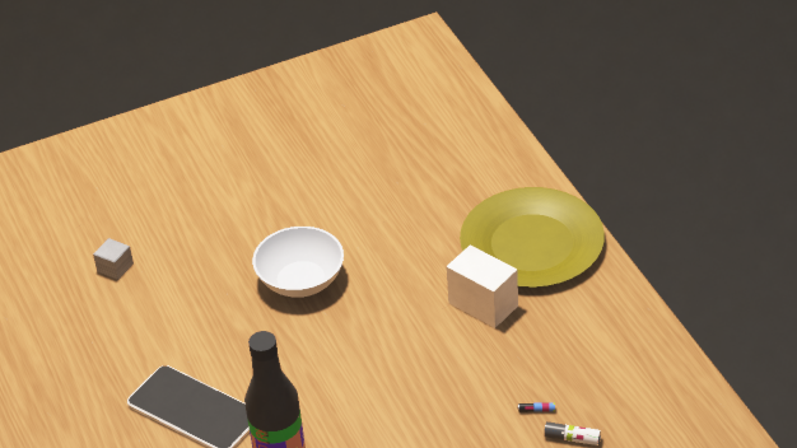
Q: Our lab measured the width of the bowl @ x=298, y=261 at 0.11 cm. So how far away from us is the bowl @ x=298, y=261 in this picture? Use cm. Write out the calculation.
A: 0.11 cm can't be right, so I'll go by the picture.
Physical size ≈ 11.2 cm
Endpoints: (253, 262), (341, 262)
Size in the image = 341 − 253 = 88 px
Focal length ≈ 2030 px
Distance from the camera = focal length × physical size / size in the image = 2030 × 11.2 / 88 = 258.4 cm
